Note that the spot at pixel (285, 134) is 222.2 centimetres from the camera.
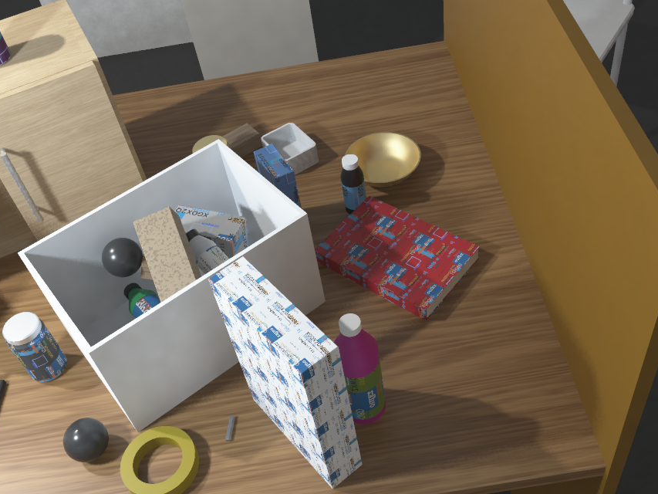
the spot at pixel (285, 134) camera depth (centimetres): 222.2
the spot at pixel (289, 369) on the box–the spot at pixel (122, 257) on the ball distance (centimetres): 62.4
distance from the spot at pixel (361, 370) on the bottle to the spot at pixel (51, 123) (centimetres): 100.1
